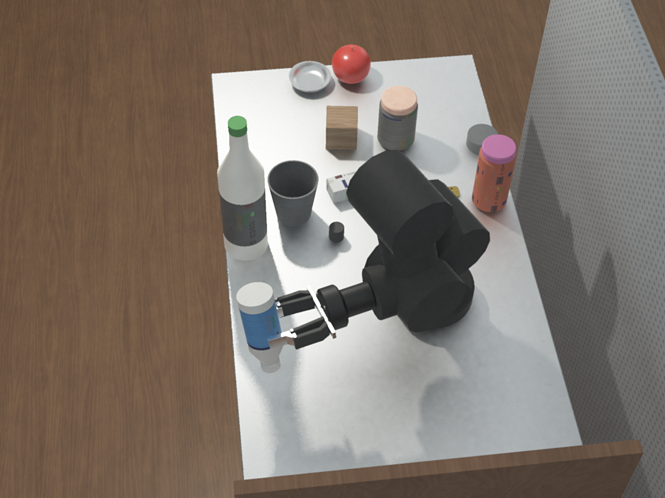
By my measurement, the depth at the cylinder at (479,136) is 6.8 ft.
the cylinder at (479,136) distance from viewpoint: 6.8 ft
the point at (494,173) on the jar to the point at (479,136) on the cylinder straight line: 0.6 ft
